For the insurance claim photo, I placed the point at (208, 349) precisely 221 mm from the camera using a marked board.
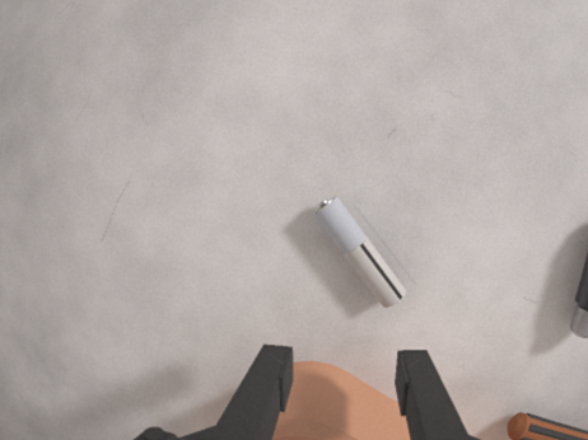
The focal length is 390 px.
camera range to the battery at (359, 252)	181 mm
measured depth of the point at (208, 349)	221 mm
